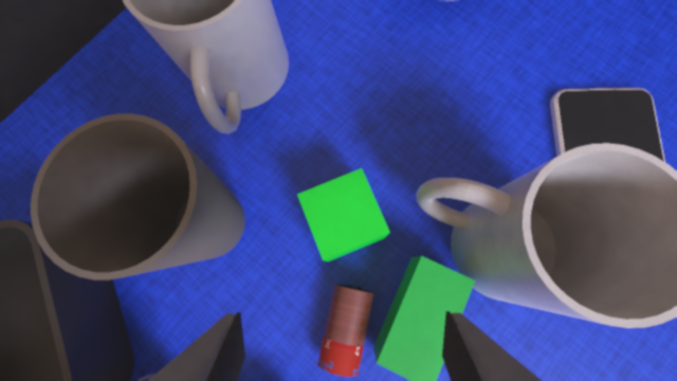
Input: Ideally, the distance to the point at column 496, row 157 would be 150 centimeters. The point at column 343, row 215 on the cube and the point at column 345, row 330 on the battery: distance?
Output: 6.9 centimeters.
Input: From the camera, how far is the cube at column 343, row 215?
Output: 21.5 centimeters.
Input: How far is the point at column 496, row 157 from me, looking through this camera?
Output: 26.1 centimeters.
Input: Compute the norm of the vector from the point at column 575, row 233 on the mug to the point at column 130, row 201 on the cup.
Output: 26.7 centimeters.
